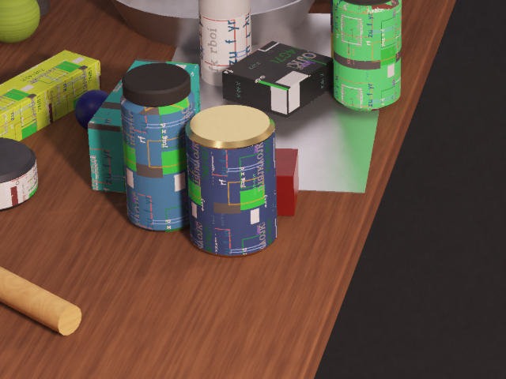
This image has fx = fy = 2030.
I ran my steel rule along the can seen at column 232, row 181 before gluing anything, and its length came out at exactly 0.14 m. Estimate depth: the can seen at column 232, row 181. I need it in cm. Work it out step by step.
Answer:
True span ~ 14.0 cm (from the question)
Edges: (229, 105), (233, 257)
Apparent span = sqrt((233 - 229)**2 + (257 - 105)**2) = 152 px
Depth = focal length * true span / apparent span = 2030 * 14.0 / 152 = 187.0 cm
